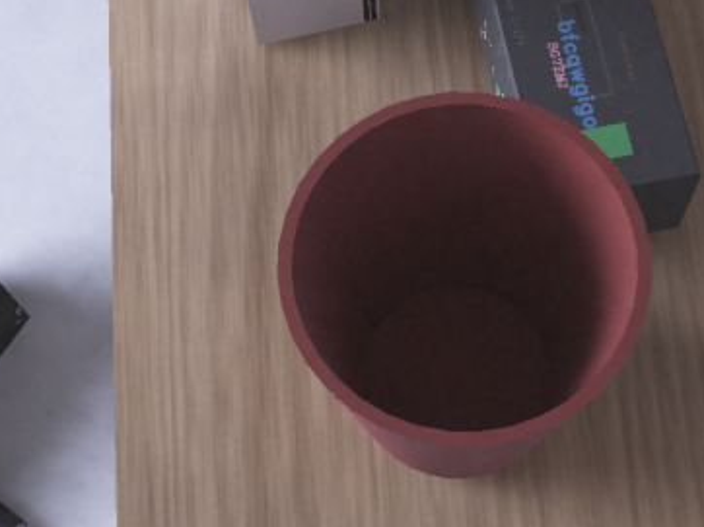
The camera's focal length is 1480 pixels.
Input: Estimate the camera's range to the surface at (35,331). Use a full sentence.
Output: Measured from the camera, the surface at (35,331) is 1078mm away.
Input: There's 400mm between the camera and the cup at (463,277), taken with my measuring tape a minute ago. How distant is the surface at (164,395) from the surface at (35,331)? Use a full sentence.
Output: Taking depth into account, the surface at (35,331) and the surface at (164,395) are 706mm apart.
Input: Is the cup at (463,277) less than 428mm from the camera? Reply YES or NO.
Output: YES
